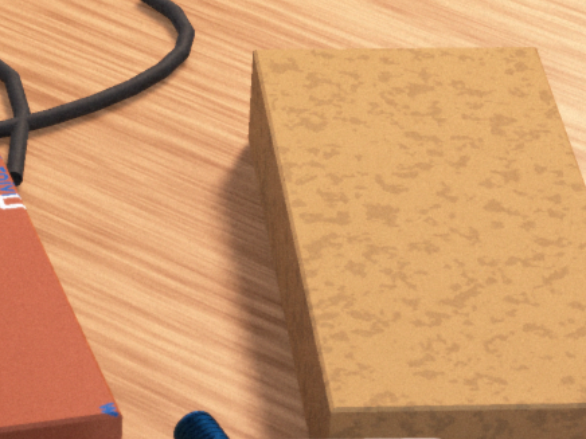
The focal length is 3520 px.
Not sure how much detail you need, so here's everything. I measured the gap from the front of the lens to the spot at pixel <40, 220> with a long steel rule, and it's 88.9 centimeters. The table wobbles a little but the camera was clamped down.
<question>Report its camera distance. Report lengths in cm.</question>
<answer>88.9 centimeters</answer>
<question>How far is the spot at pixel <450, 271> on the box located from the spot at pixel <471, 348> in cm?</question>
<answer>3.2 centimeters</answer>
